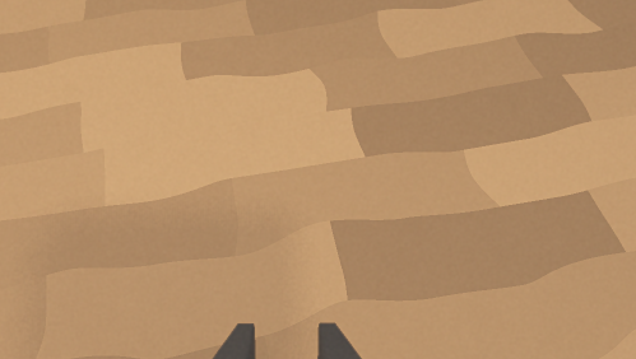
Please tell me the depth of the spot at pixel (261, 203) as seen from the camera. 0.274 m.
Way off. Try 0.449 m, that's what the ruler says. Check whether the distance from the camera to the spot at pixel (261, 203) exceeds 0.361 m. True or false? True.
